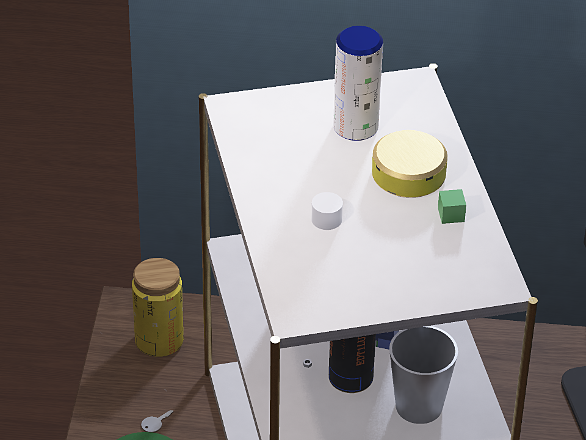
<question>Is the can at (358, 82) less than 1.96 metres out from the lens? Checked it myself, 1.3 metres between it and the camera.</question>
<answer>Yes</answer>
